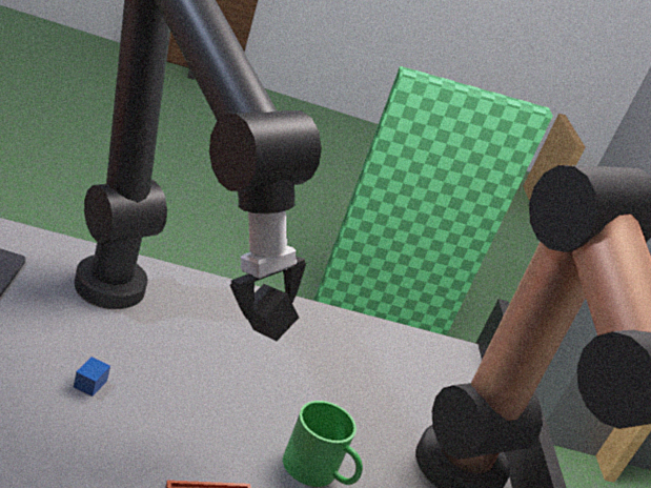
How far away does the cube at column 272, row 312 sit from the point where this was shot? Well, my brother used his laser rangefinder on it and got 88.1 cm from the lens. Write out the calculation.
Depth ≈ 88.1 cm (from the question)
There's nothing to calculate: the depth is 88.1 cm.
